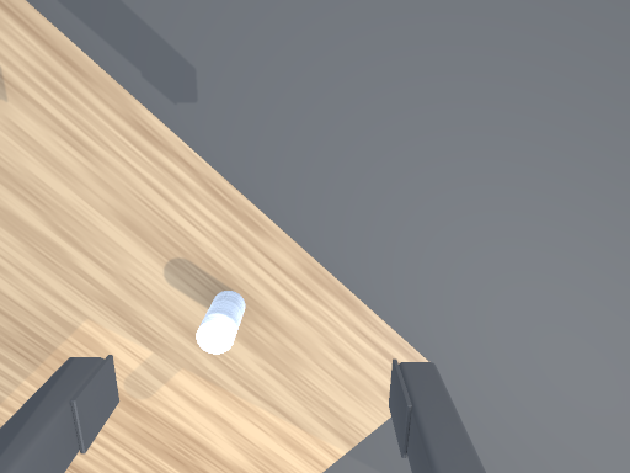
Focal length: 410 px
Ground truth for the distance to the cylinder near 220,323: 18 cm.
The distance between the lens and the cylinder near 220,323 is 18 cm.
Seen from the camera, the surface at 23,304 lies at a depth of 21.2 cm.
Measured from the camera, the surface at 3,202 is 19.6 cm away.
